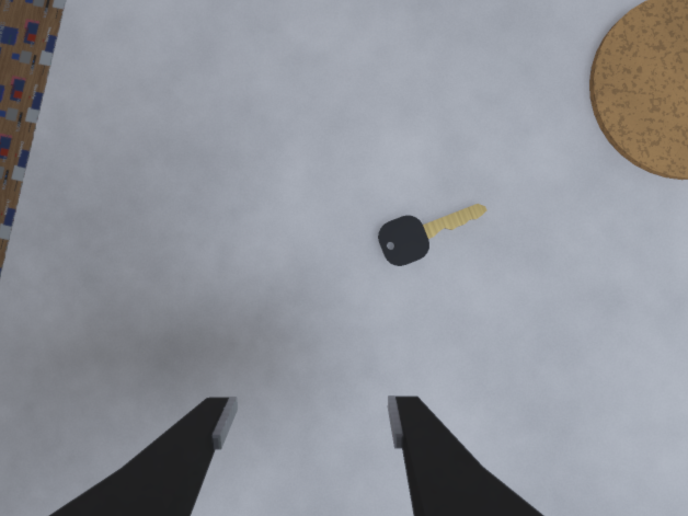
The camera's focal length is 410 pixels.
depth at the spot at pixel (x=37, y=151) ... 21.6 centimetres
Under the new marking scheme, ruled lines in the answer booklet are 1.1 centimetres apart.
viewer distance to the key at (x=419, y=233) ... 20.8 centimetres
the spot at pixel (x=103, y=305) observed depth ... 21.3 centimetres
